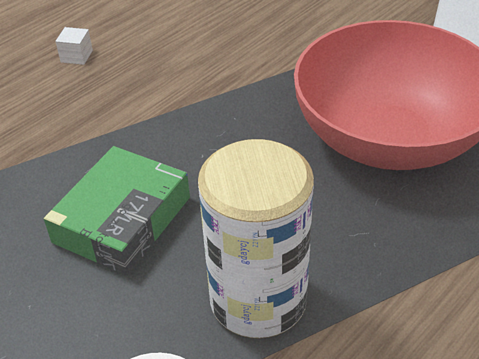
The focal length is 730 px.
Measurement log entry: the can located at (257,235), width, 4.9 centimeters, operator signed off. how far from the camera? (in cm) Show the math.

Physical span = 4.9 cm, as given
Edge pixels: (203, 239), (309, 239)
Span in the image = 309 - 203 = 106 px
Distance from the camera = focal length * physical span / span in the image = 730 * 4.9 / 106 = 33.7 cm
